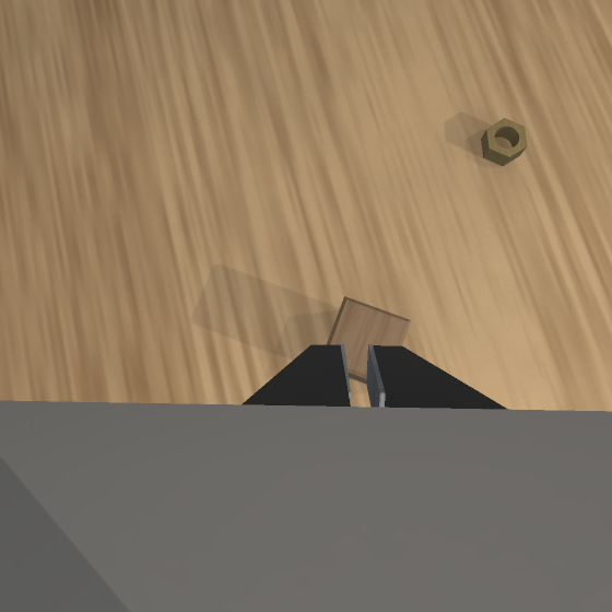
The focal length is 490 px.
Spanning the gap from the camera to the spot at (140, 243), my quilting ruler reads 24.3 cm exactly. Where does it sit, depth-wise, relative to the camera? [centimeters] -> 24.3 cm.
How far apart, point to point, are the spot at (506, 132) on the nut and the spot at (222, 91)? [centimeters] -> 14.6 cm.
